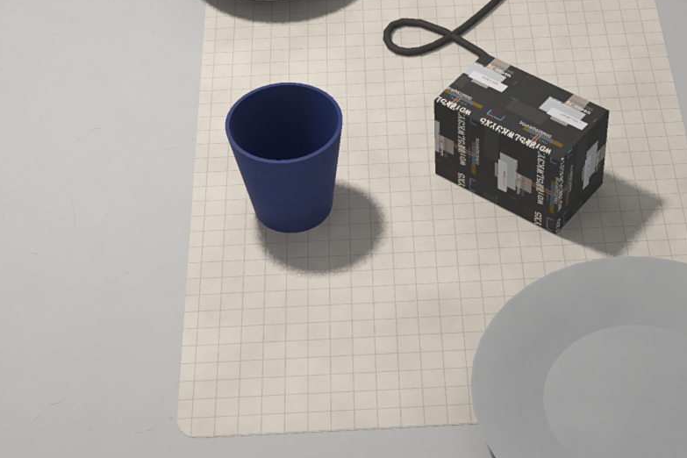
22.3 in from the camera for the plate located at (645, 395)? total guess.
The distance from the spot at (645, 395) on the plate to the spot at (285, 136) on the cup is 13.7 in.
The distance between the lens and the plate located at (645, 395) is 42.7 in.
